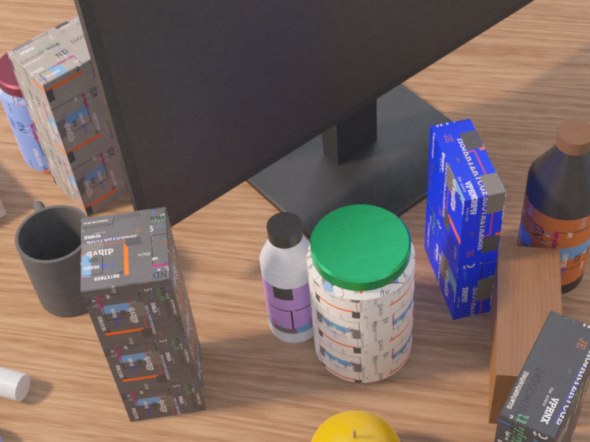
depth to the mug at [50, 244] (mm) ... 988
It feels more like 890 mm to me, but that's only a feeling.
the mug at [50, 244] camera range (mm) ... 988
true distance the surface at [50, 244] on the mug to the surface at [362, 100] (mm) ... 336
